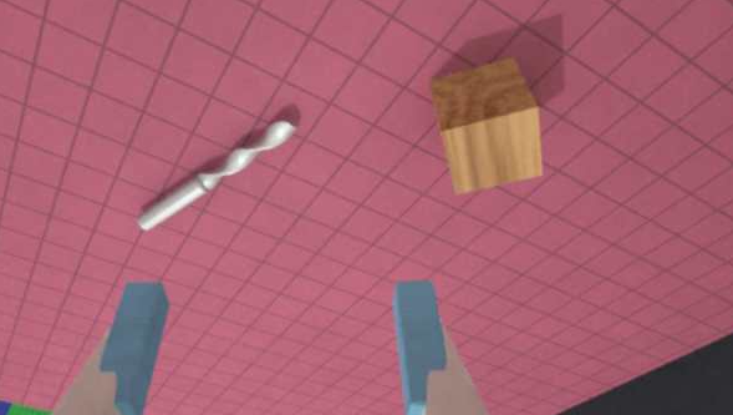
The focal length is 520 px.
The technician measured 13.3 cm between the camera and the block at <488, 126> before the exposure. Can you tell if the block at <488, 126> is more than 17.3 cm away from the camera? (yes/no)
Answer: No.
